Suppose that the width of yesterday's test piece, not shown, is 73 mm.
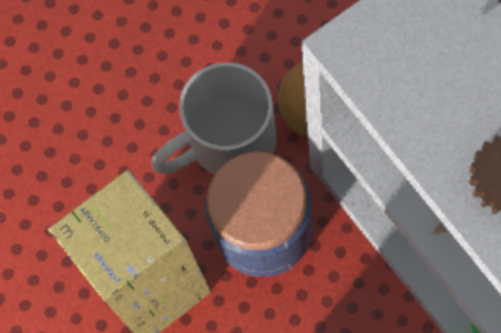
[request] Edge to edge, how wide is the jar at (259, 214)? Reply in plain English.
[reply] The width of the jar at (259, 214) is 81 mm.
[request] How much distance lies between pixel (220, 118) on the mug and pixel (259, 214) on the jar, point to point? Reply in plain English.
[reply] The direct distance between pixel (220, 118) on the mug and pixel (259, 214) on the jar works out to 154 mm.
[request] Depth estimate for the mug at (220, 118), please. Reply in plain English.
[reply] In camera coordinates, the mug at (220, 118) has a depth of 1134 mm.
